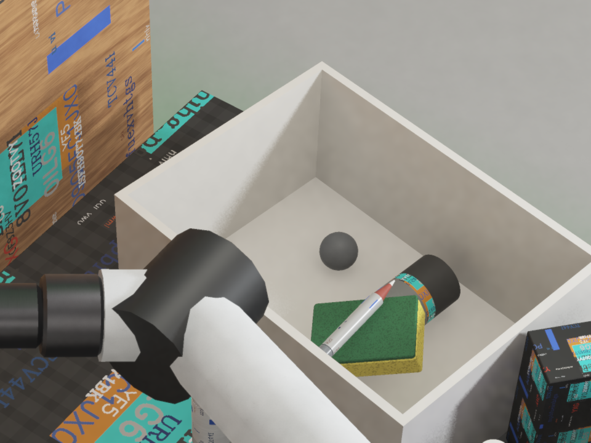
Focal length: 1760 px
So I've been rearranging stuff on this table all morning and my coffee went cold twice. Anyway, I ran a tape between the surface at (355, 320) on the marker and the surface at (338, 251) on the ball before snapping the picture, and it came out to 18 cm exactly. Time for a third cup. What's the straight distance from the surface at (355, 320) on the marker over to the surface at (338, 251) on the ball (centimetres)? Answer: 18
